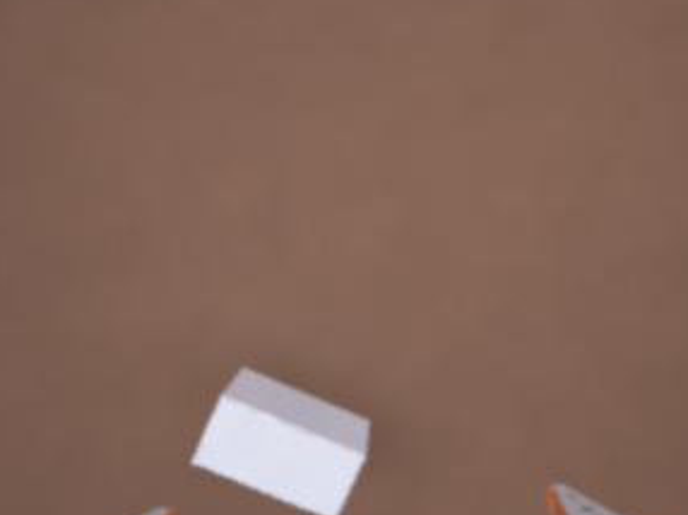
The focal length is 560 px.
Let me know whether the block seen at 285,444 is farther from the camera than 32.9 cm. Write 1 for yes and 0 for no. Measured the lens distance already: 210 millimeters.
0
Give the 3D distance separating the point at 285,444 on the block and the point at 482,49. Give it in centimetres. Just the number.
16.8
